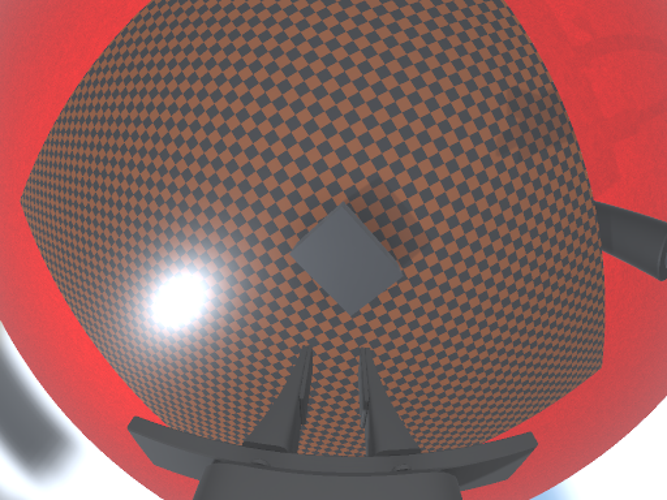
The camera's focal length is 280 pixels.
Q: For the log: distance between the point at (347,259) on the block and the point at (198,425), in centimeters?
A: about 37.5 cm
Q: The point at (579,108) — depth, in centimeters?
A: about 79.4 cm
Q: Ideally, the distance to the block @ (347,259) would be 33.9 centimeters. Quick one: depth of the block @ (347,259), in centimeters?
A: about 21.1 cm
